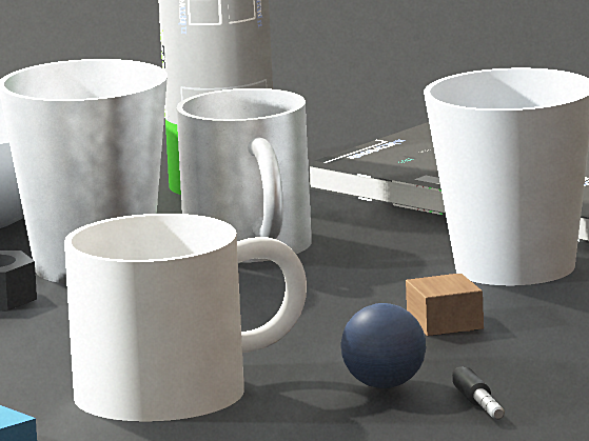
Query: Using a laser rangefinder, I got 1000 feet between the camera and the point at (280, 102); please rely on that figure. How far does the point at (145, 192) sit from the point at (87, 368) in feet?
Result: 0.7 feet
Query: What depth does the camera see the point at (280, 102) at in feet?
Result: I think there's been a mix-up: it looks like 7.4 feet, not 1000 feet.
